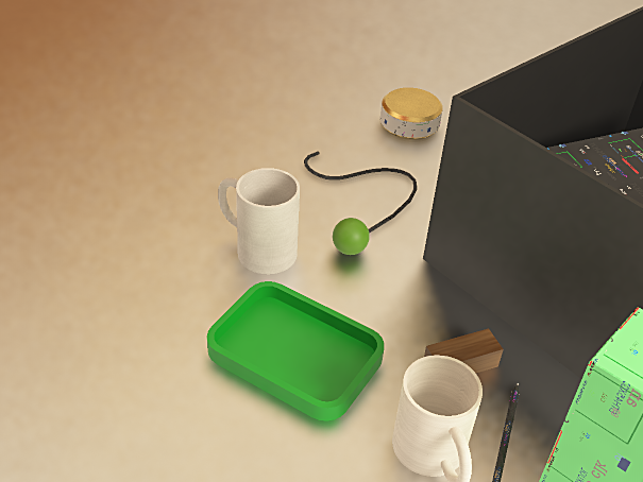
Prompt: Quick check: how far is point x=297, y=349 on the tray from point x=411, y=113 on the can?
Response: 426 mm

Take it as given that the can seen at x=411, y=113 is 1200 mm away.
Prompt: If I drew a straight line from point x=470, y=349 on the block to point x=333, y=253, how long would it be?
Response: 229 mm

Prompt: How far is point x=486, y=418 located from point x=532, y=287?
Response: 153 mm

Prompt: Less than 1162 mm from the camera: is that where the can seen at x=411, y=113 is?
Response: no

